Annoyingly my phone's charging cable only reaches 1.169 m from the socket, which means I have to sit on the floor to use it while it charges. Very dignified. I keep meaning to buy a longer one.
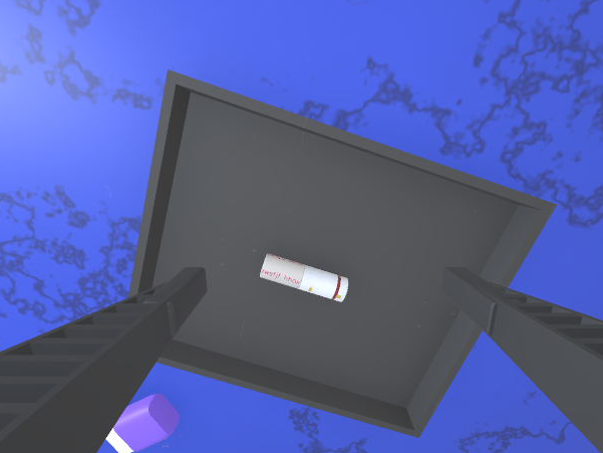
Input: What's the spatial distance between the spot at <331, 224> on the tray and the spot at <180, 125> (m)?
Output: 0.098
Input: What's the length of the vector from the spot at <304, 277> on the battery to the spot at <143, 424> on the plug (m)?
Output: 0.154
